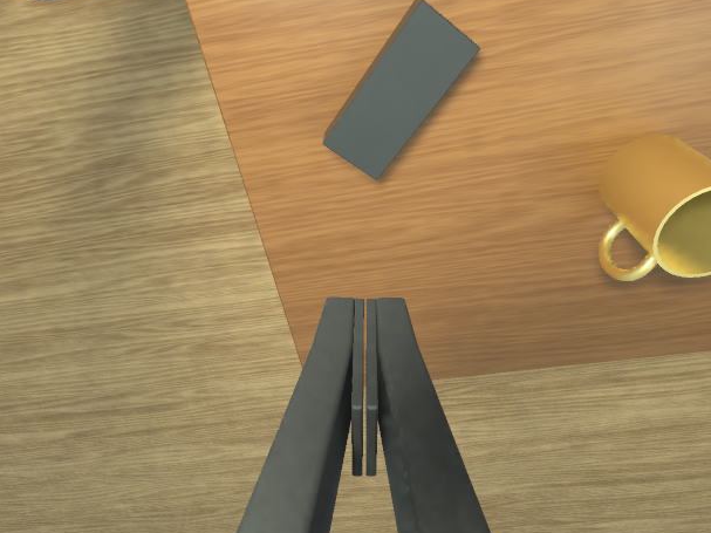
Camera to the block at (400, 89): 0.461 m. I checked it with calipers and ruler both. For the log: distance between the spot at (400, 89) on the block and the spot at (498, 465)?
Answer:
2.009 m.
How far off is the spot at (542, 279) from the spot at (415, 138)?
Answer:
0.248 m.
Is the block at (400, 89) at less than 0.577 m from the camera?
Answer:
Yes.
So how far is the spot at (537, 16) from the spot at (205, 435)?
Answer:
1.983 m.
